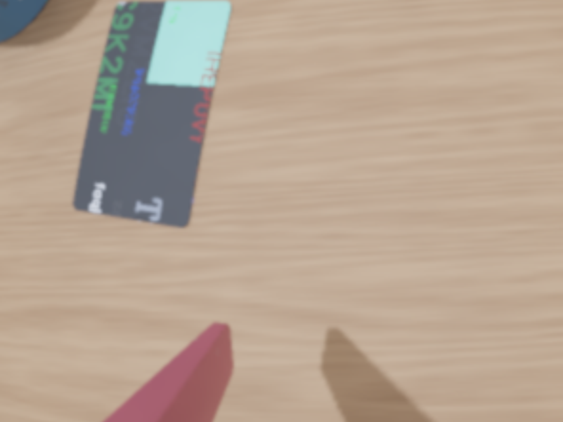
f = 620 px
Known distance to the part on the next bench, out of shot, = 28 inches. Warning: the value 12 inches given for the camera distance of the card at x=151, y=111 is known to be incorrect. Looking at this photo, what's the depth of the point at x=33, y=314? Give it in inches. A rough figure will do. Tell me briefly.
Roughly 10 inches from the viewpoint.
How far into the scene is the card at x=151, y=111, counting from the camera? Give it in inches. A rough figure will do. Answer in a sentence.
The camera is 9 inches from the card at x=151, y=111.
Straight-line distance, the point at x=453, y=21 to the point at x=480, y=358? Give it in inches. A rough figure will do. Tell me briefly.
About 4 inches.
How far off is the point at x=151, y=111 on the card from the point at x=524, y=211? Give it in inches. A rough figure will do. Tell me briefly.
Roughly 5 inches in a straight line.
